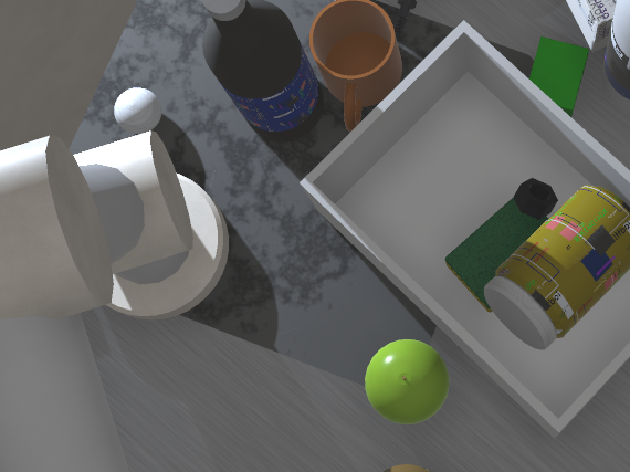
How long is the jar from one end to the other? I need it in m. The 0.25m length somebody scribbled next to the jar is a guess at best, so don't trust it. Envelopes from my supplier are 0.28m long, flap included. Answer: Around 0.15m, longest side.
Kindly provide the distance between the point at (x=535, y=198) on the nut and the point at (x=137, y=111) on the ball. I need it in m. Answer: Close to 0.37m.
